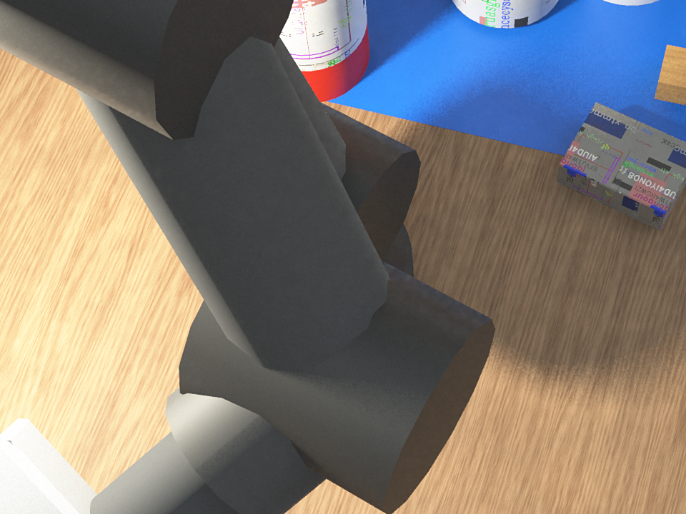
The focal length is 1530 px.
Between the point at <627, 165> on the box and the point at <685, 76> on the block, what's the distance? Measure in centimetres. approximately 7.9 cm
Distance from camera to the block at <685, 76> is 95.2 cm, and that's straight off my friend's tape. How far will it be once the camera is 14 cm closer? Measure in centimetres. 81.2 cm
